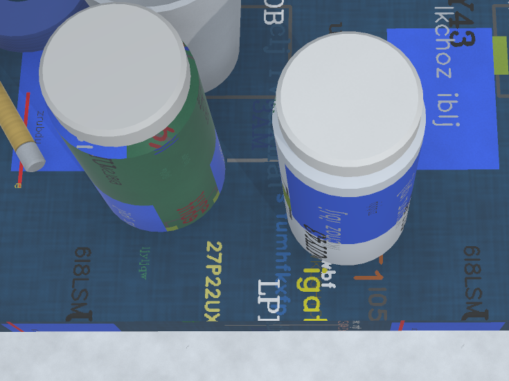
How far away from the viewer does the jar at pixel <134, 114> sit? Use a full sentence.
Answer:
The distance from the camera to the jar at pixel <134, 114> is 40.8 cm.
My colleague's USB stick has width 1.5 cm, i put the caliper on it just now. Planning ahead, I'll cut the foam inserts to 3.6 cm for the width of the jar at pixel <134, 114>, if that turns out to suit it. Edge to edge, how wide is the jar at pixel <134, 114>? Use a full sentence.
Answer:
The span of the jar at pixel <134, 114> from edge to edge is 6.2 cm.
